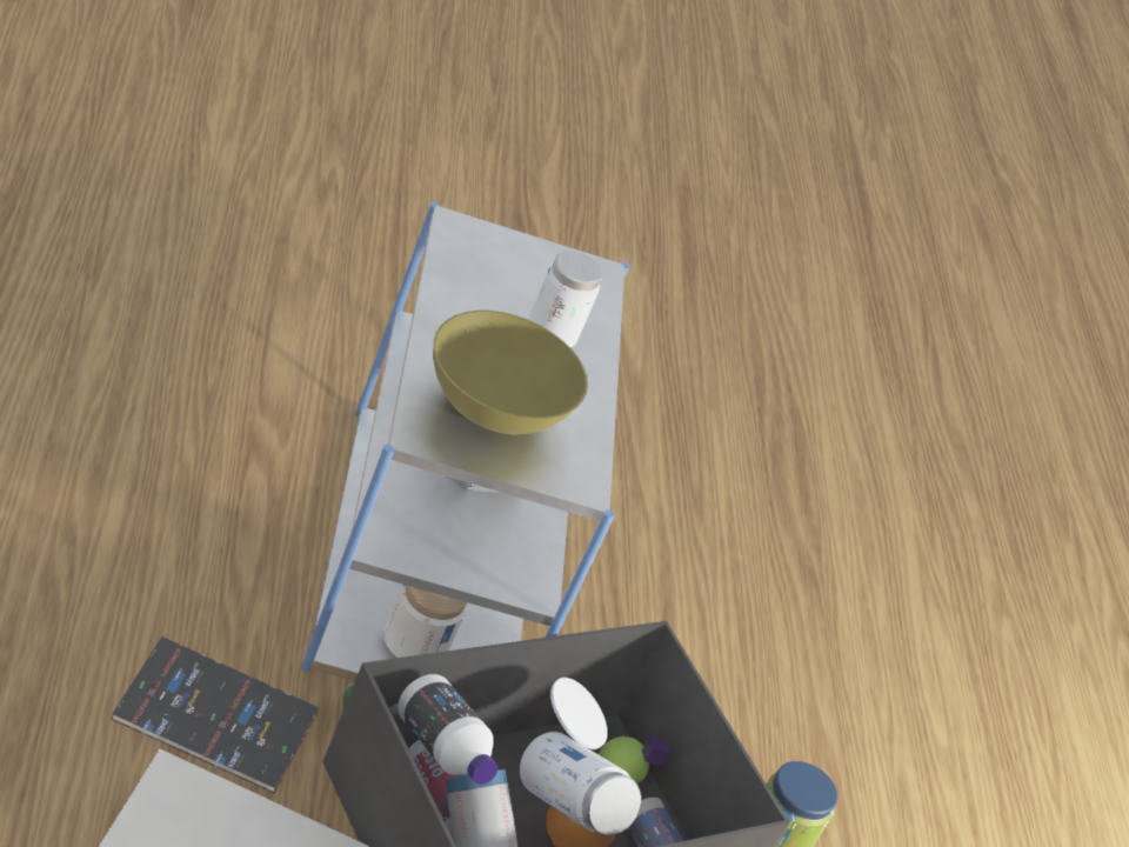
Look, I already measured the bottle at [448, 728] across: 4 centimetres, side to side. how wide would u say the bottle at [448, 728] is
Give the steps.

Physical span ≈ 4.0 cm (given)
So the width is 4.0 cm.
